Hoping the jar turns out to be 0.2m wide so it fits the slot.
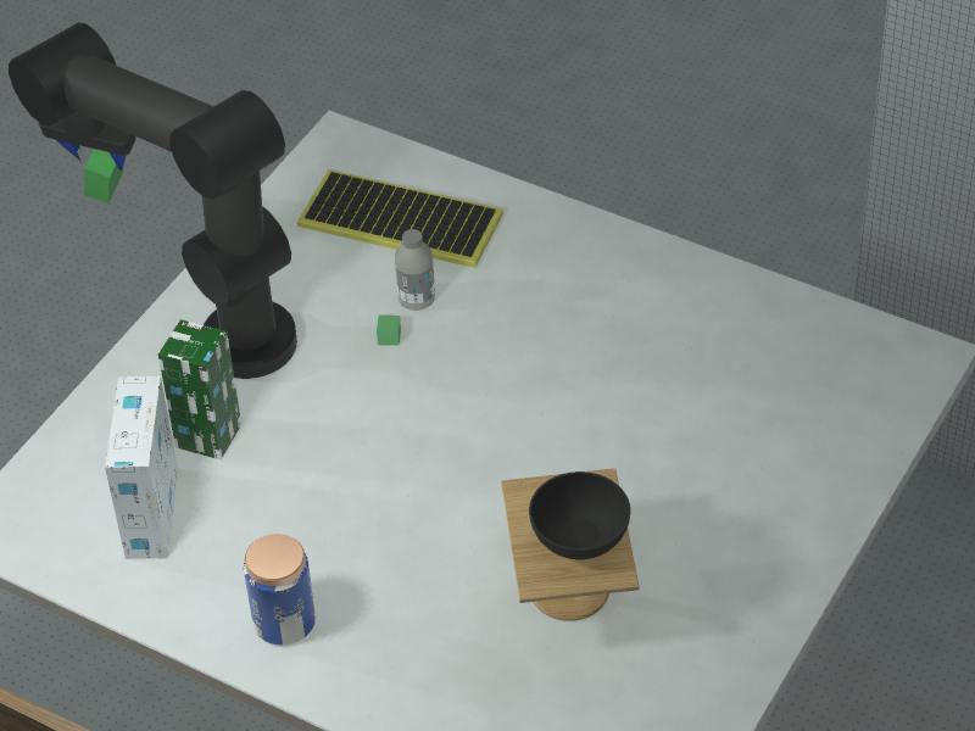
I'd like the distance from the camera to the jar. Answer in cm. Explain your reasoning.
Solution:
Physical span ≈ 8.6 cm
Edges: (247, 594), (311, 583)
Span in the image = √((311 − 247)² + (594 − 583)²) = 65 px
Focal length ≈ 2440 px
Distance = focal length × physical span ÷ span in the image = 2440 × 8.6 ÷ 65 = 322.8 cm
